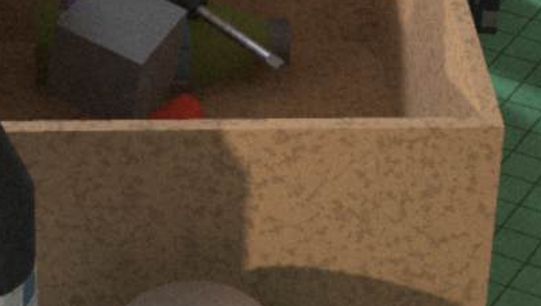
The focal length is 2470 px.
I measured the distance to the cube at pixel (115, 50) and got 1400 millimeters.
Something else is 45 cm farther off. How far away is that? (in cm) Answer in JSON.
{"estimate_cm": 185}
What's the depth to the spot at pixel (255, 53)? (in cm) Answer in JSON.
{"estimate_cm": 144.9}
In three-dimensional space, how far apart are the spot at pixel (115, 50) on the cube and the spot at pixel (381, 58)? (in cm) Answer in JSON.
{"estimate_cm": 22.4}
